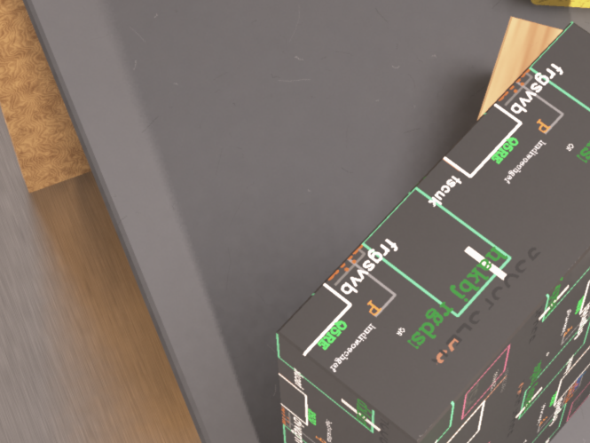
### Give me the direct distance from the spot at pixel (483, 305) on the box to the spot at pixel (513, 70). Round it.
25 centimetres

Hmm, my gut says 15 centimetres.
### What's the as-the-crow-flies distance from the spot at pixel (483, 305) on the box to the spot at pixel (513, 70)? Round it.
25 centimetres

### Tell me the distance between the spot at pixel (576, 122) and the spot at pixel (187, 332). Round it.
25 centimetres

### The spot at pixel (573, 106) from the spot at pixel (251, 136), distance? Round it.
26 centimetres

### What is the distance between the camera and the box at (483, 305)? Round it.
59 centimetres

